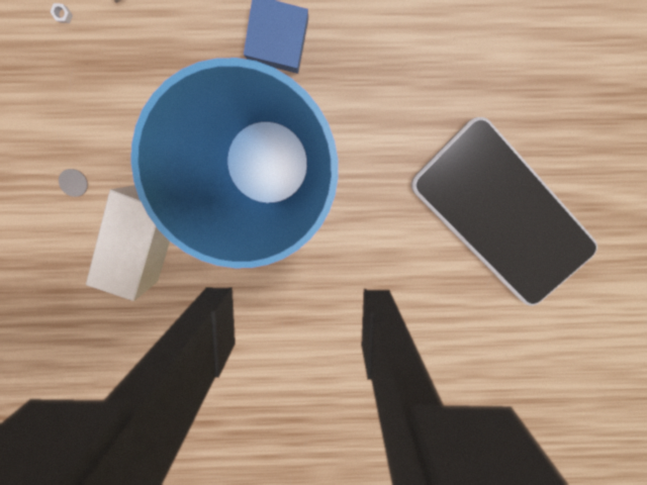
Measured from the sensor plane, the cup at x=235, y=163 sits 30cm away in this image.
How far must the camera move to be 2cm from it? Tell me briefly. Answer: It works out to 28cm.
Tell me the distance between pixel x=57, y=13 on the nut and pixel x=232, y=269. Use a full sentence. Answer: The straight-line distance between pixel x=57, y=13 on the nut and pixel x=232, y=269 is 24cm.
